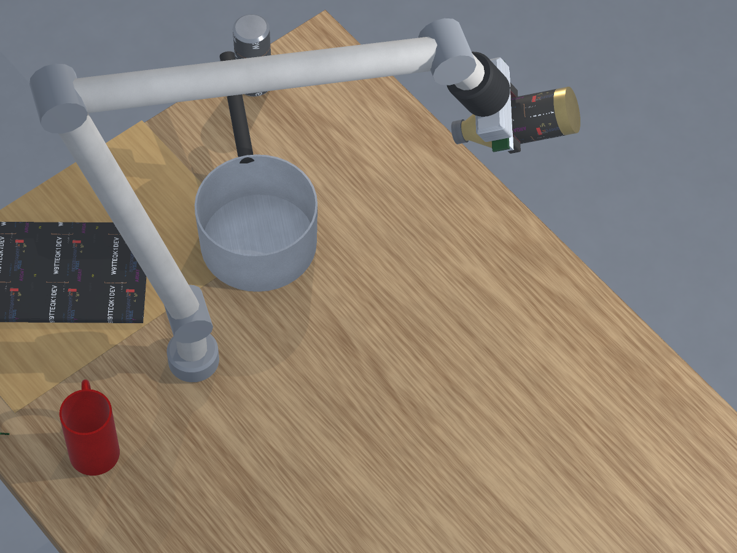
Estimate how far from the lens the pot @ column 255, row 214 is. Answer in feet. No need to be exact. 10
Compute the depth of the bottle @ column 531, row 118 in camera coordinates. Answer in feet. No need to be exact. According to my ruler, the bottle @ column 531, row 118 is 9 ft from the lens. 9
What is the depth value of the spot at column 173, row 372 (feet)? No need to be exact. 10
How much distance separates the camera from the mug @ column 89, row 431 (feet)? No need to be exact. 10
